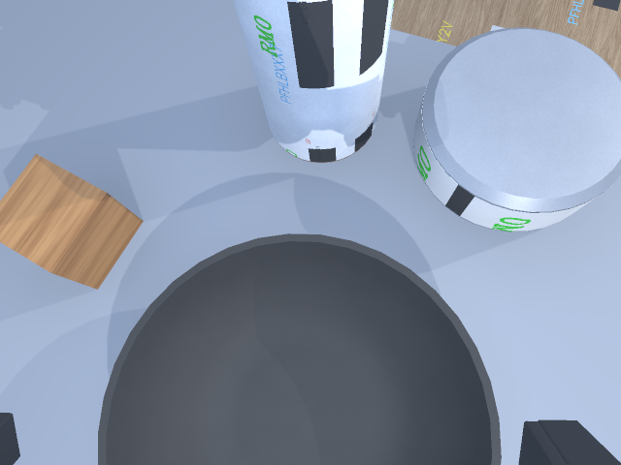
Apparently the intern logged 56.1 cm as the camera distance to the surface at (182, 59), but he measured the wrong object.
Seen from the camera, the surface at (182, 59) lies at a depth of 25.3 cm.
